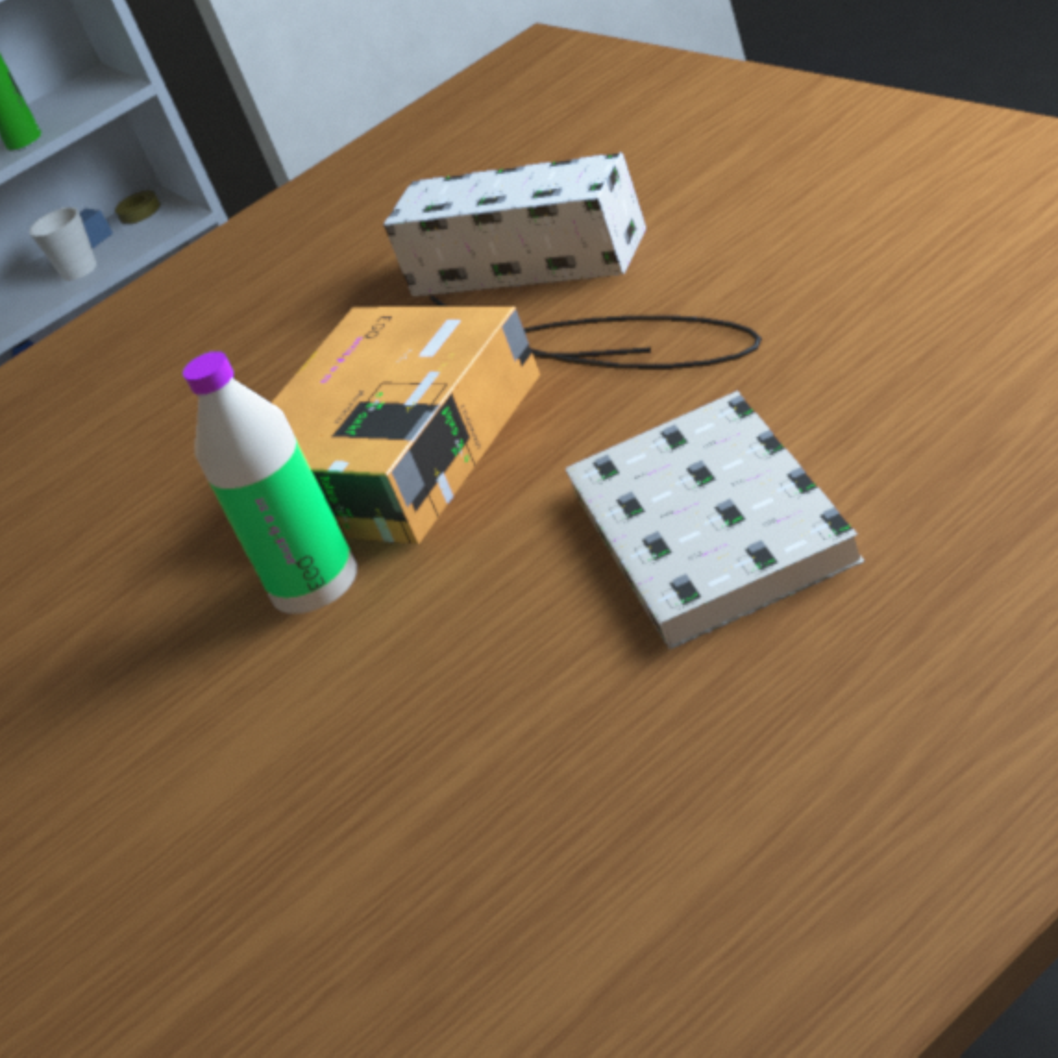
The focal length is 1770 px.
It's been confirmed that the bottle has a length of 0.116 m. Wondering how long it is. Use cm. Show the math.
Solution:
True size ≈ 11.6 cm, as given
So the length is 11.6 cm.
